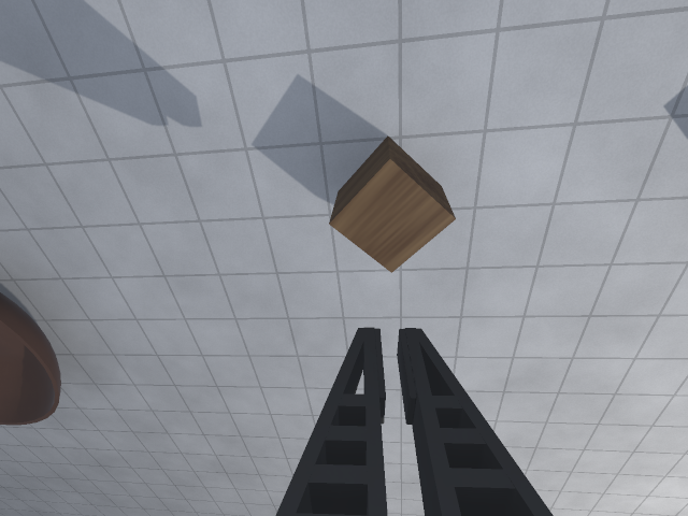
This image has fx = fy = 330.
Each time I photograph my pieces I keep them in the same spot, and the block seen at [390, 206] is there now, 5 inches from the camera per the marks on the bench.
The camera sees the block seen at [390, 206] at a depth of 5 inches.
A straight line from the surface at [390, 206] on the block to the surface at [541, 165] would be 3 inches long.
